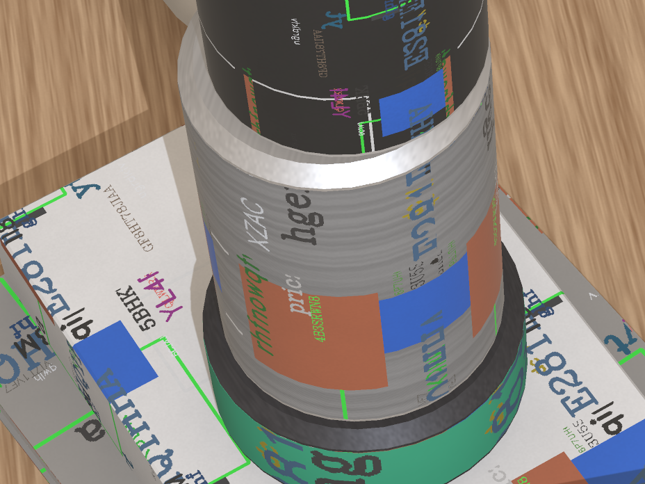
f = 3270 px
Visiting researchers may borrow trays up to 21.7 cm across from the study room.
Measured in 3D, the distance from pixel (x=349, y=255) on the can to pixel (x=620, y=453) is 13.1 cm.
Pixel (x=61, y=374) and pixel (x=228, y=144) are 19.1 cm apart.
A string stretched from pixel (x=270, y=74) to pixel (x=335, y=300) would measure 8.2 cm.
